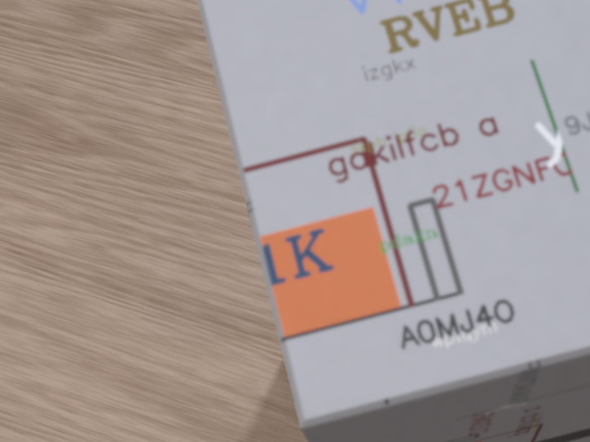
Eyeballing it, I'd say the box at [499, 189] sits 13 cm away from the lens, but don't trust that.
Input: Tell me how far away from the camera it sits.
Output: 15.6 cm
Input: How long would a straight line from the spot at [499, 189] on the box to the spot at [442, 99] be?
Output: 1.5 cm
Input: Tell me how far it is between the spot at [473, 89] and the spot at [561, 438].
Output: 7.9 cm
